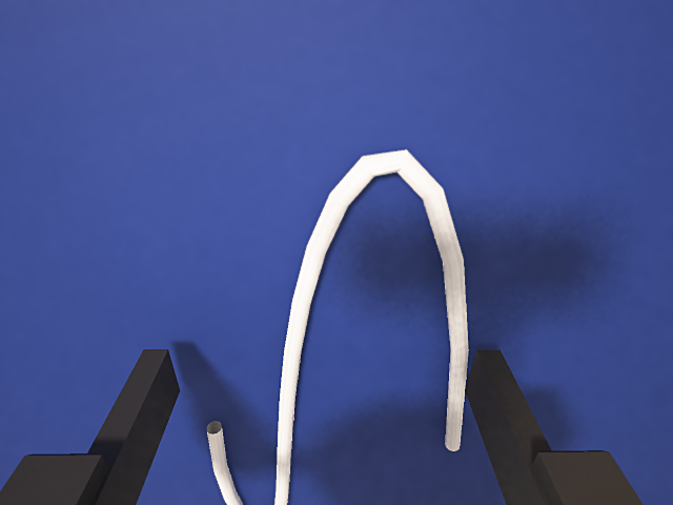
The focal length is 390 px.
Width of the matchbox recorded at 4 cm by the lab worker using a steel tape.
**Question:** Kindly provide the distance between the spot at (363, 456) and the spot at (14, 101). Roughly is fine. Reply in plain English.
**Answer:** 19 cm

